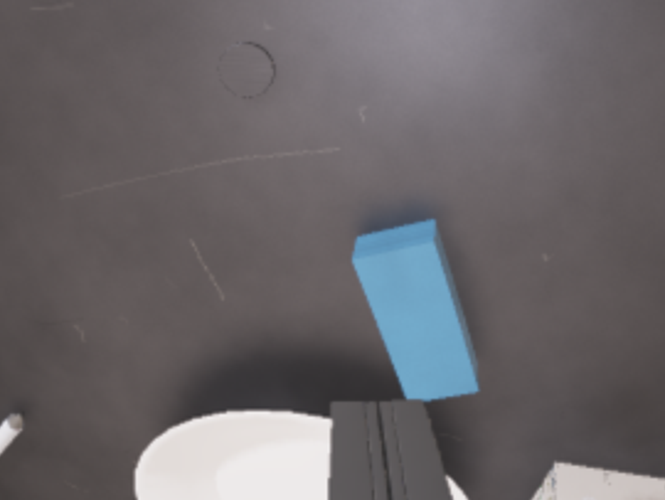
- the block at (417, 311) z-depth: 23 cm
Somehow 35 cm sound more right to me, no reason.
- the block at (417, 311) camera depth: 23 cm
